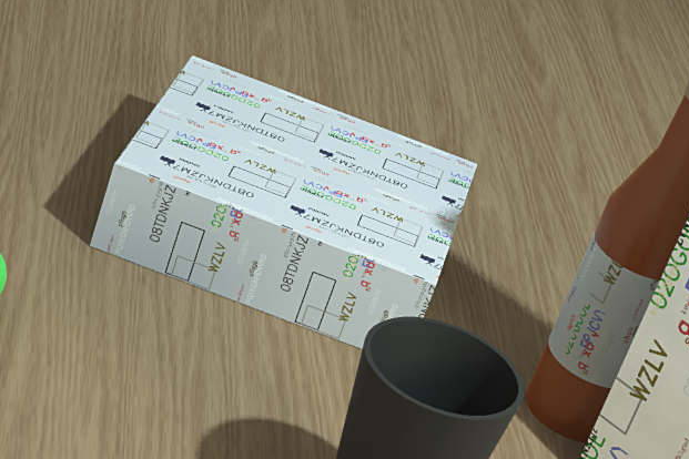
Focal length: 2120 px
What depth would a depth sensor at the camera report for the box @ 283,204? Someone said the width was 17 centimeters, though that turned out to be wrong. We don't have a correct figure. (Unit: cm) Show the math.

True span ≈ 19.3 cm
Opposite edges: (128, 146), (441, 264)
Apparent span = √((441 - 128)² + (264 - 146)²) = 335 px
Distance from the camera = focal length · true span / apparent span = 2120 · 19.3 / 335 = 122.1 cm
